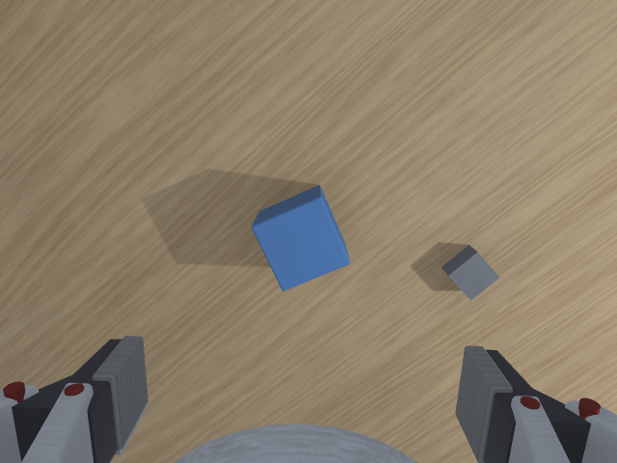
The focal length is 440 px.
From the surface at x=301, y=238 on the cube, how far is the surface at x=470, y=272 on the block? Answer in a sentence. The vector from the surface at x=301, y=238 on the cube to the surface at x=470, y=272 on the block has a length of 0.136 metres.
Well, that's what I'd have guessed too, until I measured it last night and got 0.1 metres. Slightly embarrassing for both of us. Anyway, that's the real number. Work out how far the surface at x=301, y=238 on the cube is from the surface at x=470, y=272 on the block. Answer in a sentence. Going straight from the surface at x=301, y=238 on the cube to the surface at x=470, y=272 on the block covers 0.1 metres.
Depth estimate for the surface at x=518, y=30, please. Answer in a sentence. The distance from the camera to the surface at x=518, y=30 is 0.228 metres.
